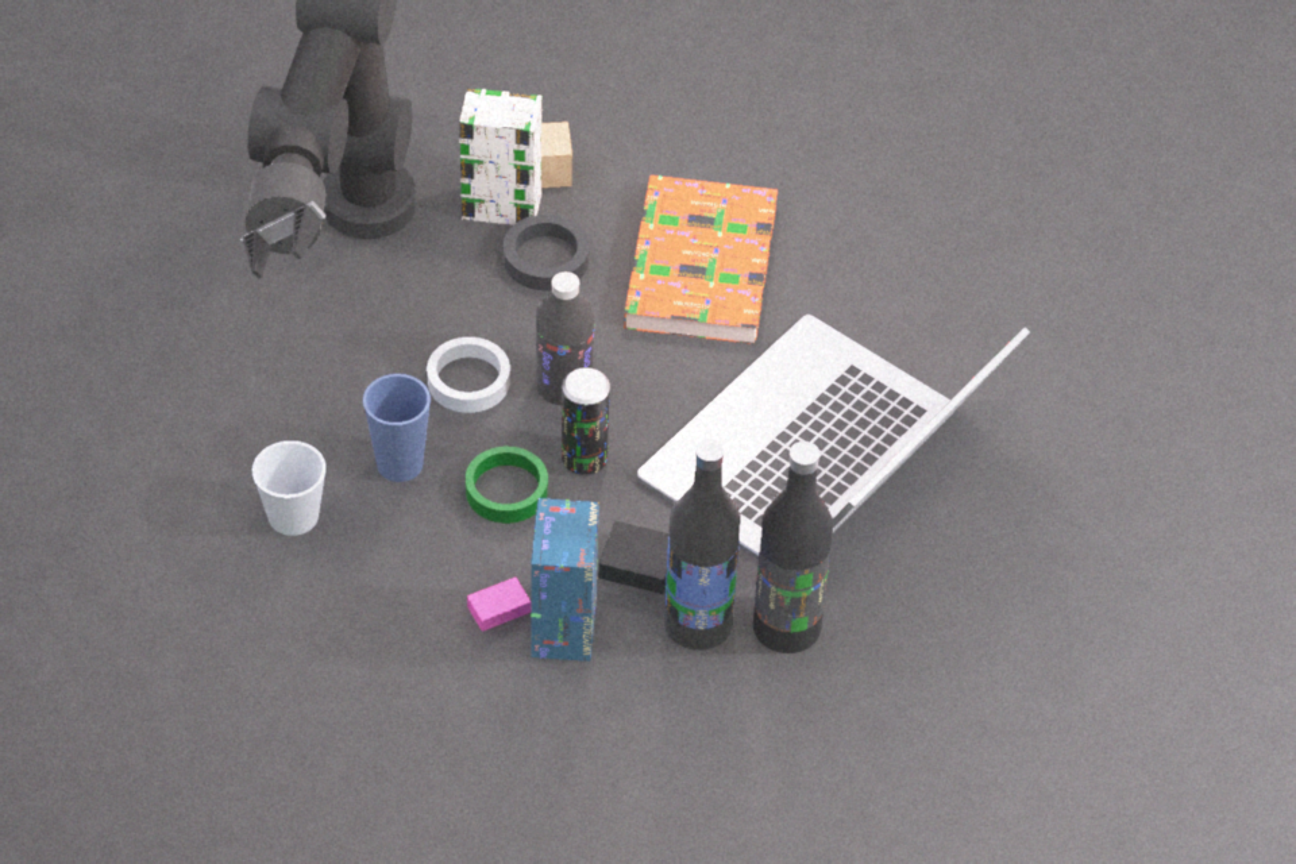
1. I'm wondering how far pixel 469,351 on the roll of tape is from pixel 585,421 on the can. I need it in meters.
0.24m
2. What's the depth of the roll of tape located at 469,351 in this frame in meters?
3.75m
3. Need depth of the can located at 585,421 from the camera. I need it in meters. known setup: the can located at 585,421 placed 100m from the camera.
That 100m doesn't fit this picture. I'd estimate 3.57m.
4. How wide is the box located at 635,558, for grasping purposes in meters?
0.07m
